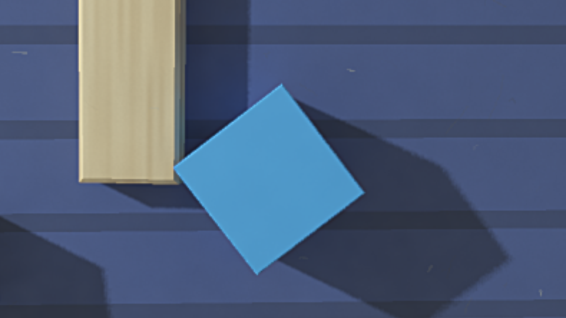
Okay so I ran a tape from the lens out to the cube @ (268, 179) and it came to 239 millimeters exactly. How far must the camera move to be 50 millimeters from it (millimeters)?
That would be 189 millimeters.
